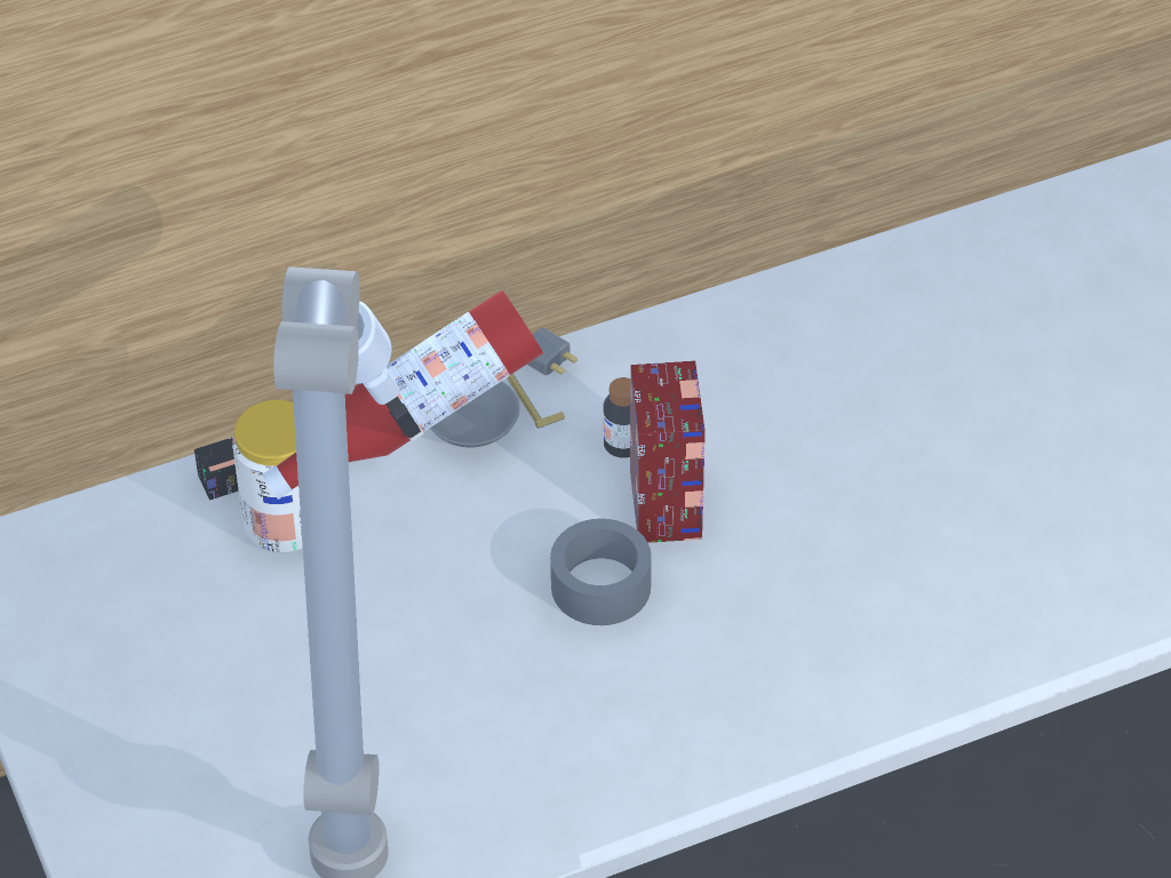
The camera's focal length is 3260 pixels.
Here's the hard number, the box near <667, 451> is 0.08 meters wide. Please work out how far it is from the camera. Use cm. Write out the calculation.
Physical size = 8.0 cm (from the question)
Edges: (630, 452), (703, 452)
Apparent size = 703 − 630 = 73 px
Distance = focal length × physical size / apparent size = 3260 × 8.0 / 73 = 357.3 cm
